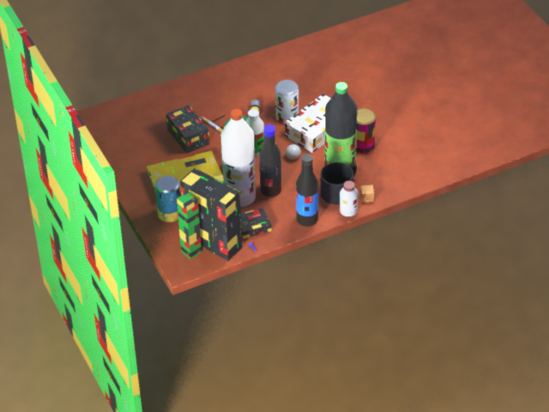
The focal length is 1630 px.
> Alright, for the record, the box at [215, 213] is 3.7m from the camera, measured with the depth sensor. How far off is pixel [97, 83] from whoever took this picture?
approximately 5.1m
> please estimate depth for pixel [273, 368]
approximately 4.3m
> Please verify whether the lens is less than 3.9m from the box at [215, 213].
yes
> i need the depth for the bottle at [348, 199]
approximately 3.8m
